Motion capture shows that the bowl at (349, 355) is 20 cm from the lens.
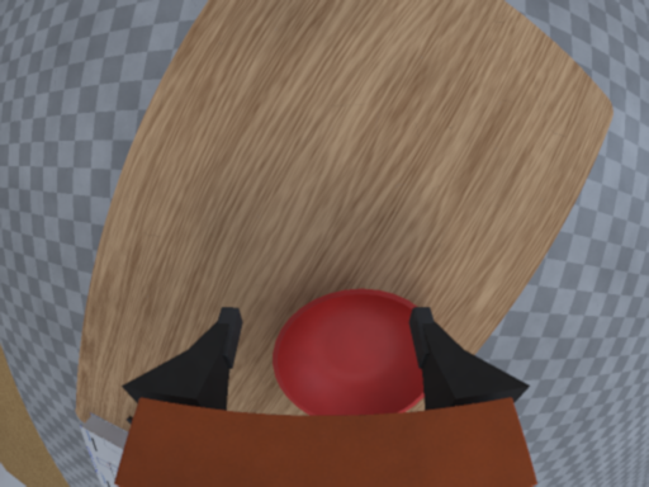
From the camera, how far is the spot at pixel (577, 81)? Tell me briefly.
Depth: 15.1 cm.
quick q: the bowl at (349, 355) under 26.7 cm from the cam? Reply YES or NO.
YES
